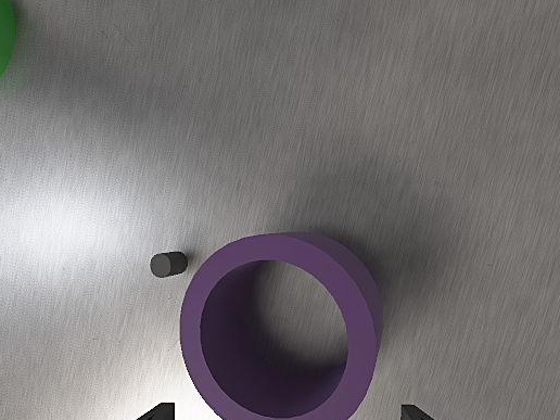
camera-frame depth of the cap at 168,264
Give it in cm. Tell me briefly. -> I'd estimate 22.7 centimetres.
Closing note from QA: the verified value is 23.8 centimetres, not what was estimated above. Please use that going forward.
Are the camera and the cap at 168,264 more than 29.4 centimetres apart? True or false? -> False.
